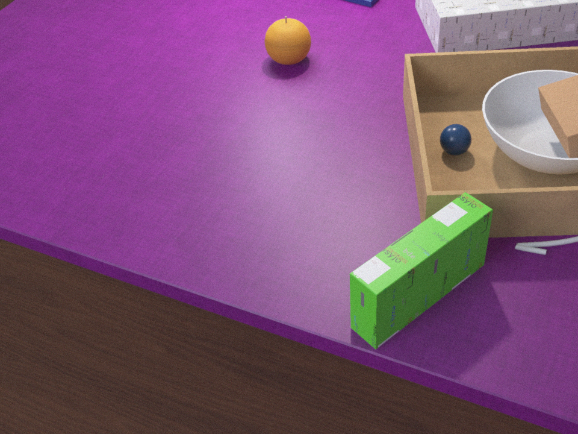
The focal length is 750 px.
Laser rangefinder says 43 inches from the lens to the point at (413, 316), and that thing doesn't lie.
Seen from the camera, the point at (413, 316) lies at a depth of 43 inches.
